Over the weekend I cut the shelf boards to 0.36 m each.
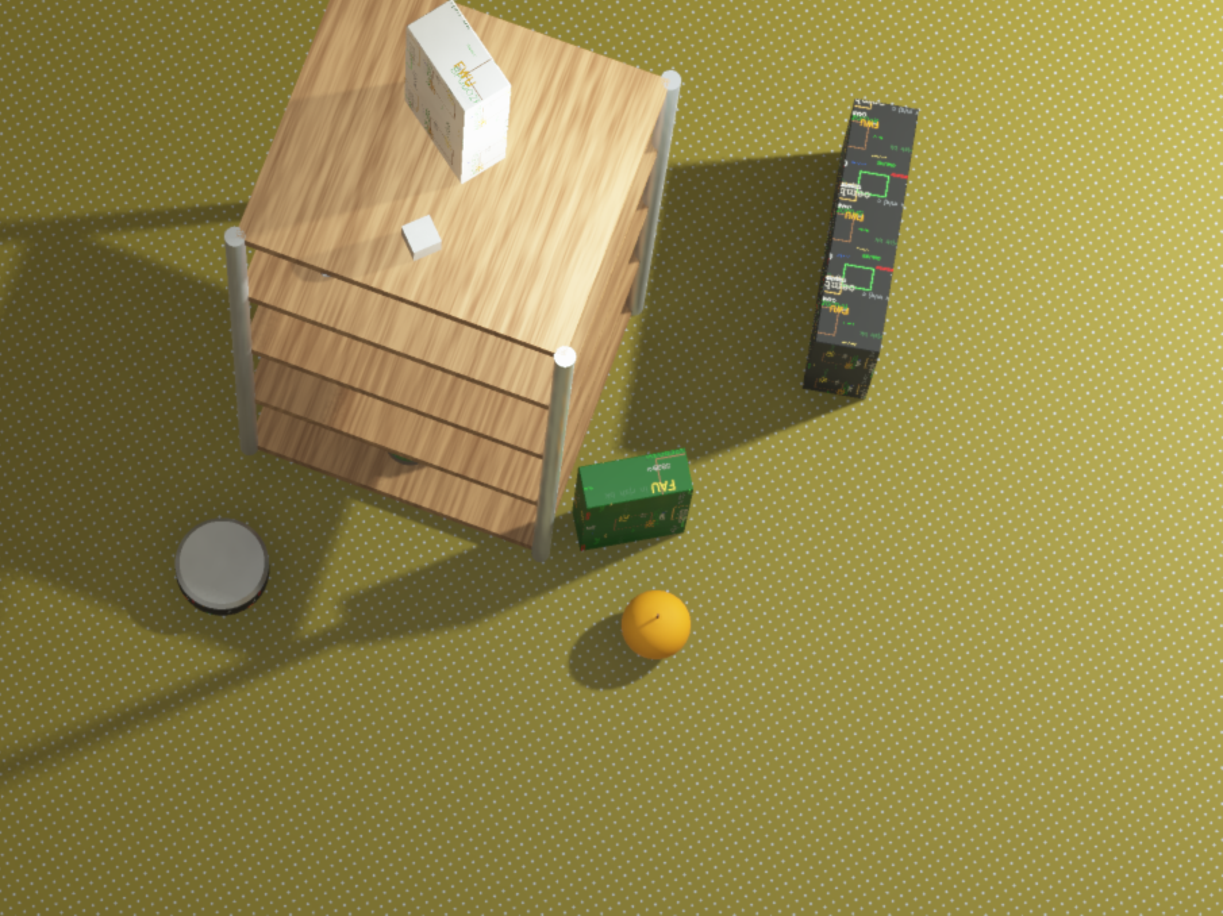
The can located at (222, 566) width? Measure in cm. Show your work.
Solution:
Depth ≈ 537.0 cm
Edges: (176, 566), (268, 566)
Span in the image = 268 − 176 = 92 px
Focal length ≈ 5940 px
Real span = depth × span in the image ÷ focal length = 537.0 × 92 ÷ 5940 = 8.3 cm
